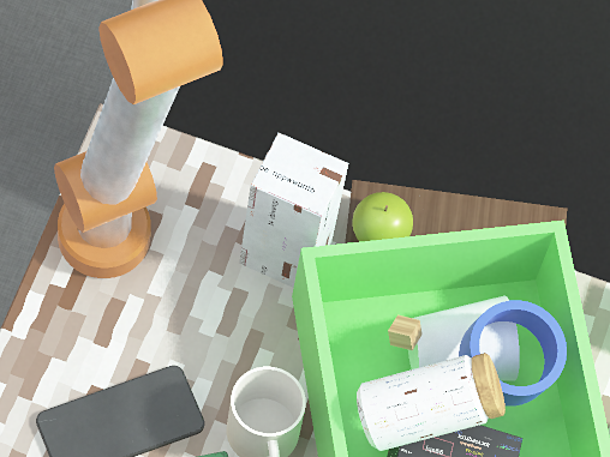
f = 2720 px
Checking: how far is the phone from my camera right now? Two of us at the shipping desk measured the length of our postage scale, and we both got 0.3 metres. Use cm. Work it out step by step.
True size ≈ 15.5 cm
Edges: (47, 448), (193, 396)
Size in pixels = √((193 − 47)² + (448 − 396)²) = 155 px
Depth = focal length × true size / size in pixels = 2720 × 15.5 / 155 = 272.0 cm
